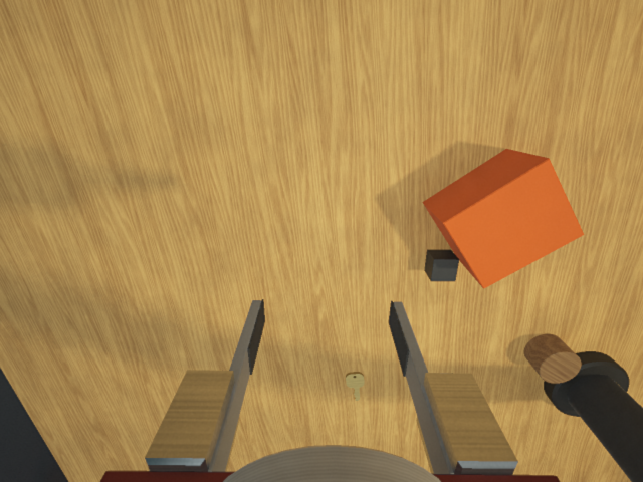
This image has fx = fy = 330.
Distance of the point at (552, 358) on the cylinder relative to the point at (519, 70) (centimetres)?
approx. 30.3 cm
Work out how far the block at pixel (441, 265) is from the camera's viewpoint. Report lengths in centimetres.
approx. 33 cm
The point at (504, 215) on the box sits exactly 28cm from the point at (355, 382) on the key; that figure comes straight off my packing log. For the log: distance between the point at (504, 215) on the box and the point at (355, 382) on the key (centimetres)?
28 cm
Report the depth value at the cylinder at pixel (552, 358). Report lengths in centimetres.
approx. 37 cm
